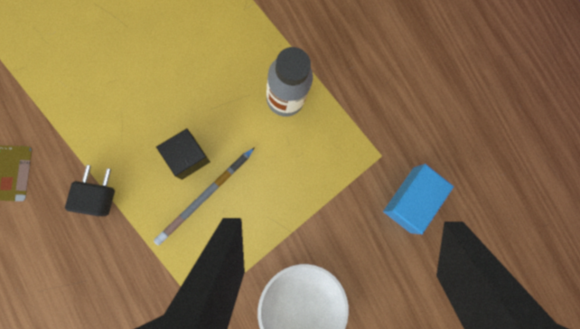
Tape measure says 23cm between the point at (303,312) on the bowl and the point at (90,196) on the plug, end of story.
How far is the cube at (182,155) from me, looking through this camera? ~34cm
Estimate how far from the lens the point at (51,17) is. ~38cm
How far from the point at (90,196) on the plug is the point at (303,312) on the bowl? 23cm
